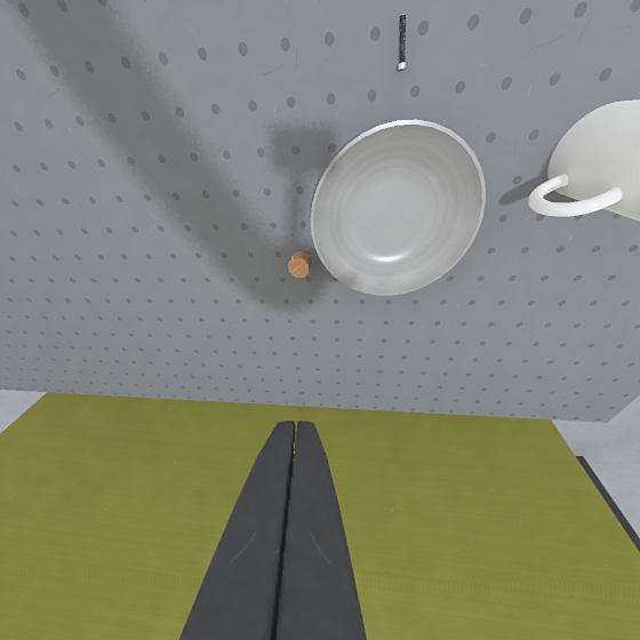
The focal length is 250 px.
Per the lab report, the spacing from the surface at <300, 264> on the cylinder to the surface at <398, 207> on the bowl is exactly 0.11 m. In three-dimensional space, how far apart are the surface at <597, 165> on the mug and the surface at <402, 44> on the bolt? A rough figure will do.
0.15 m
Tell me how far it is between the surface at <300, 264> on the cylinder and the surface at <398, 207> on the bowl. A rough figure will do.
0.11 m
